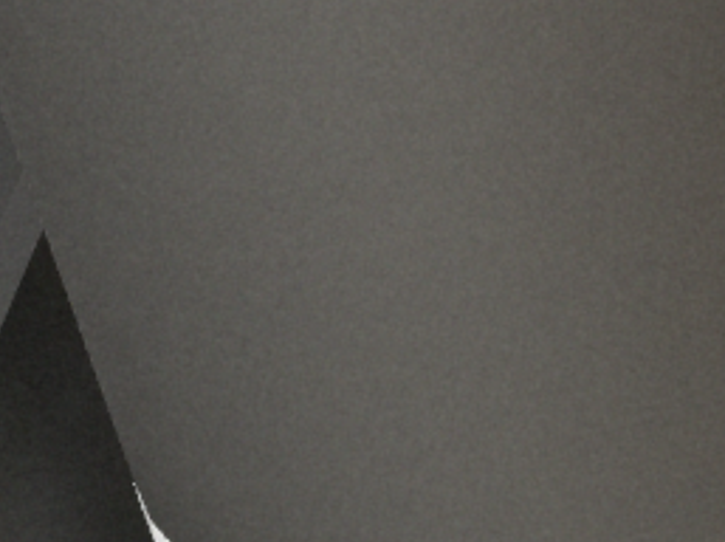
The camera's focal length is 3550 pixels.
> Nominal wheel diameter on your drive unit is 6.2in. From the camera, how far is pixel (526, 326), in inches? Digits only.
13
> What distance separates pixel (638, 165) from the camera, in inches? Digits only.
12.8
